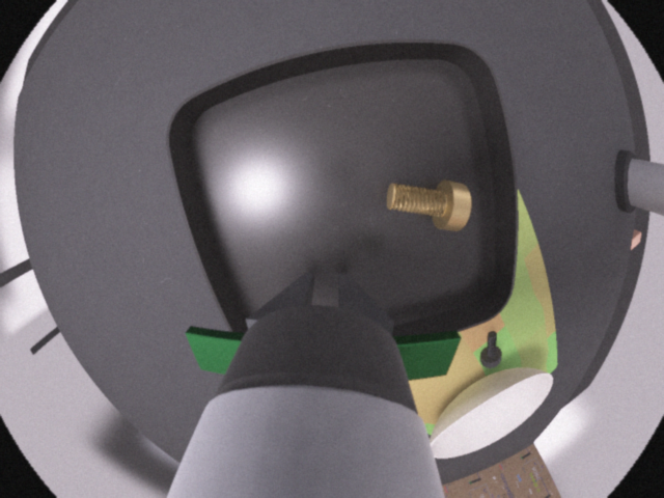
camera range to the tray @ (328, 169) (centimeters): 13.8
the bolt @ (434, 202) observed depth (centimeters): 12.2
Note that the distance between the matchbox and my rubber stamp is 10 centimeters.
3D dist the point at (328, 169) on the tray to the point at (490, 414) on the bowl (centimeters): 37.9
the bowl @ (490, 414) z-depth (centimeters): 21.7
